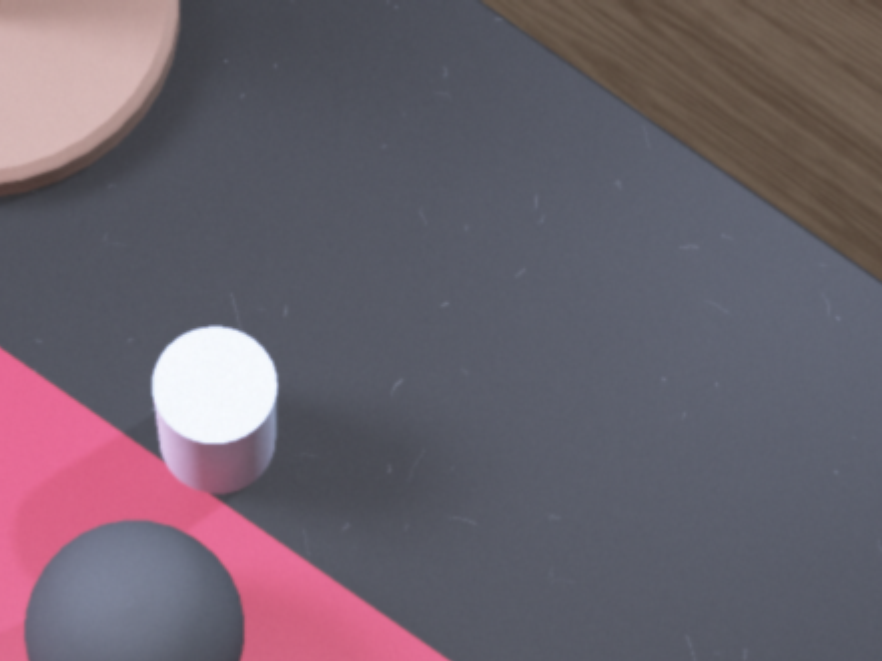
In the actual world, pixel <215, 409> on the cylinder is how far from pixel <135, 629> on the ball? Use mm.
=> 66
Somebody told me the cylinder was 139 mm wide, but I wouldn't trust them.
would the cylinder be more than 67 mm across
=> No.
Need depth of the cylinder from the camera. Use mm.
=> 558
